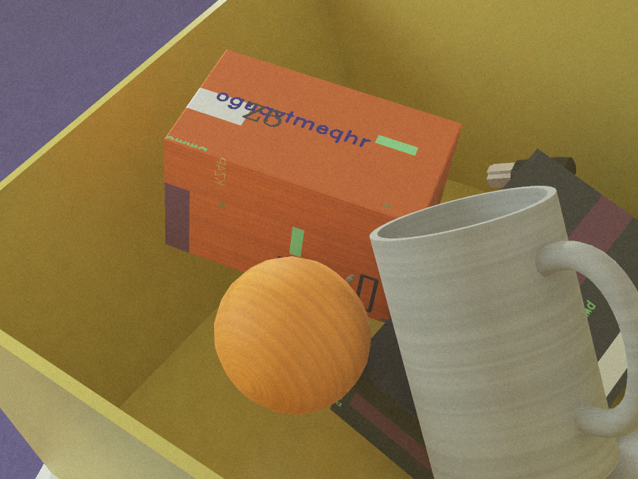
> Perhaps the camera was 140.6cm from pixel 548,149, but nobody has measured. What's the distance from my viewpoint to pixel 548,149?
58.2cm
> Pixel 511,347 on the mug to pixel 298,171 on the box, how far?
13.9cm
